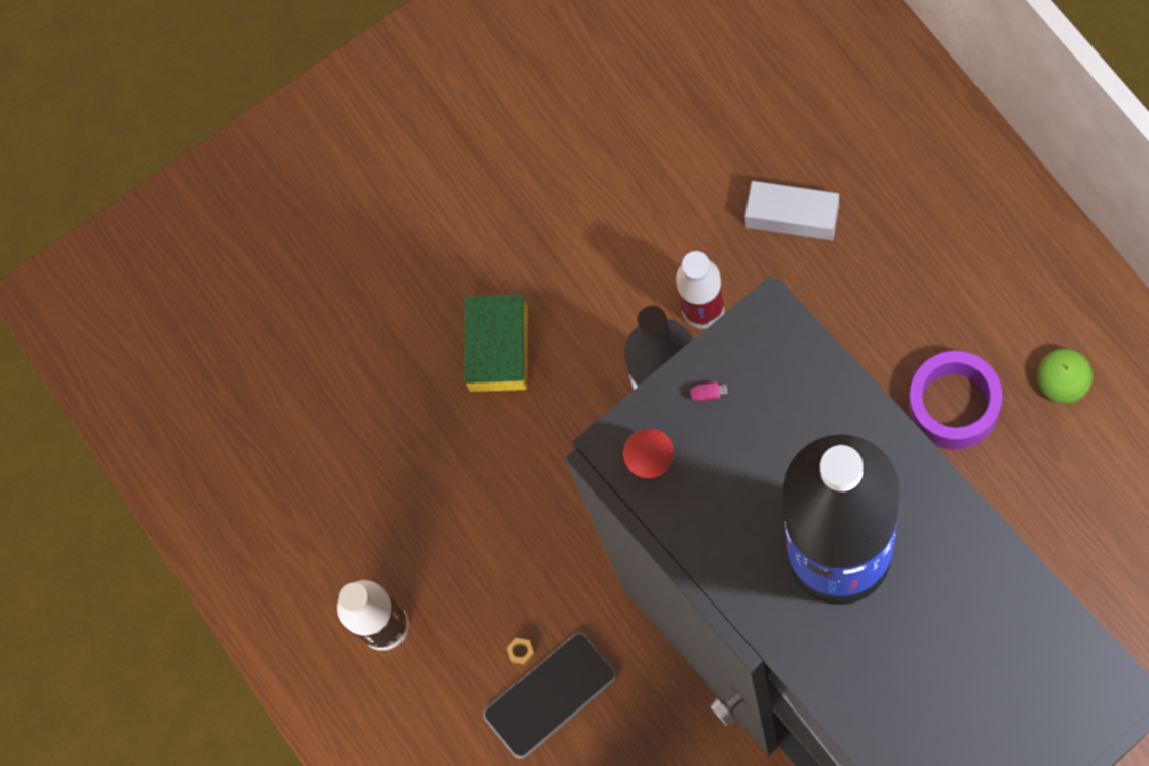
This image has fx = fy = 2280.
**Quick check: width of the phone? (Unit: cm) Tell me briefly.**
That'd be about 7 cm.

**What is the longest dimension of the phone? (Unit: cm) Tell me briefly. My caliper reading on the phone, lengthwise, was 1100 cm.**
About 14 cm, going by the photo. Is 1100 cm a typo?

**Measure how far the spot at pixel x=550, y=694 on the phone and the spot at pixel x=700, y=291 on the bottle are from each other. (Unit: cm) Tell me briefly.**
My estimate is 48 cm.

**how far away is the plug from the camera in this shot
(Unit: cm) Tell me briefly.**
Somewhere near 197 cm.

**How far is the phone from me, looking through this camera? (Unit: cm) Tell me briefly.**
Looks like 251 cm.

